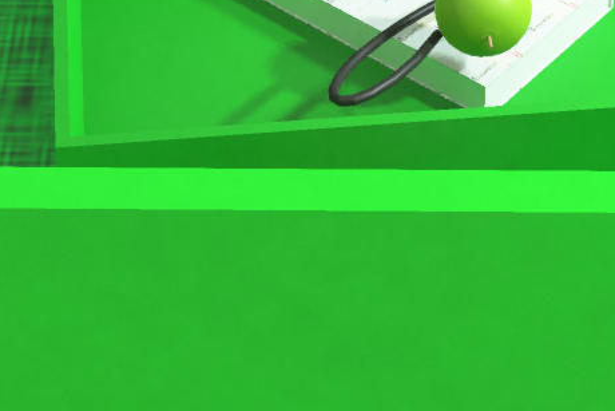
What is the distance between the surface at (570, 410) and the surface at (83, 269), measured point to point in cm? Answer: 18.5 cm
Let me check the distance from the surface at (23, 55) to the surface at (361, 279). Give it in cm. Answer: 95.7 cm
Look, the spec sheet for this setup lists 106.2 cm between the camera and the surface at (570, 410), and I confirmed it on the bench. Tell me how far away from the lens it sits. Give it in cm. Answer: 106.2 cm
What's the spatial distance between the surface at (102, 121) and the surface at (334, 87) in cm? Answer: 18.4 cm
